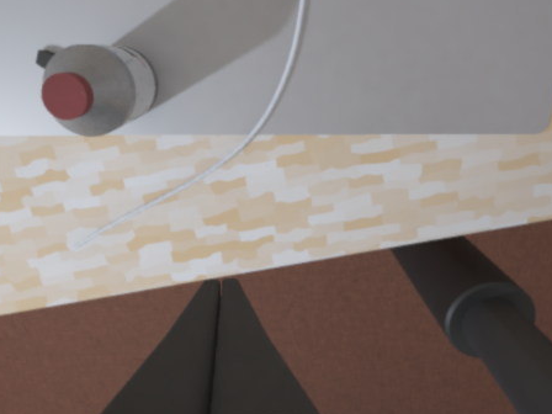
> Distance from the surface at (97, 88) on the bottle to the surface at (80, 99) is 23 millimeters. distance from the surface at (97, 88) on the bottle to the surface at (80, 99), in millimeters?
The answer is 23 millimeters.
